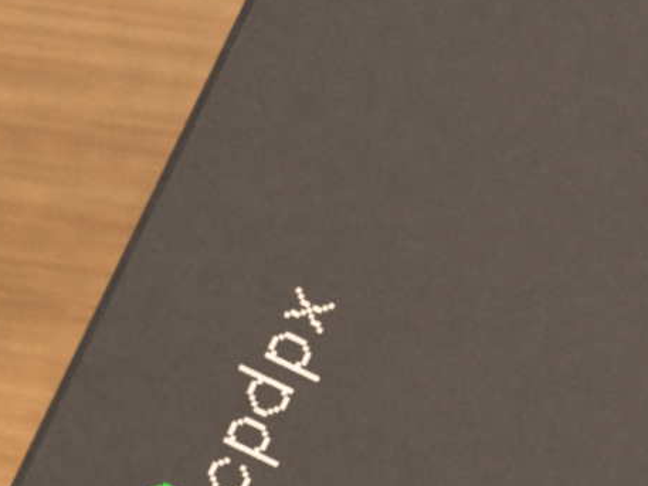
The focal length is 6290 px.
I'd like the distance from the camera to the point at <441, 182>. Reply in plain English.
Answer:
Close to 51.2 centimeters.
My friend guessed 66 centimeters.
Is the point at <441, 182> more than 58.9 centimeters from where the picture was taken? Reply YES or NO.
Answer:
NO.
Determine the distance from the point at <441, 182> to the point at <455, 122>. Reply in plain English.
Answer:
Estimated: 0.5 centimeters.
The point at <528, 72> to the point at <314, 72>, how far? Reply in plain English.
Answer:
About 1.7 centimeters, straight-line.
